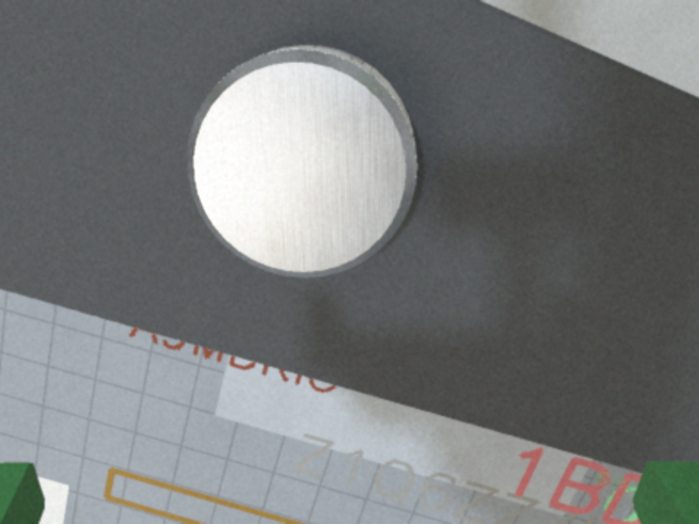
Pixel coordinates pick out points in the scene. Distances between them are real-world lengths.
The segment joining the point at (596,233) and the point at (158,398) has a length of 21 cm.
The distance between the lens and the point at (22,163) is 28 cm.
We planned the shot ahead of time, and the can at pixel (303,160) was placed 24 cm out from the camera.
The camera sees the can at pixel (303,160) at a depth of 24 cm.
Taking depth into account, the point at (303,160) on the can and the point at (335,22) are 6 cm apart.
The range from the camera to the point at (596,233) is 28 cm.
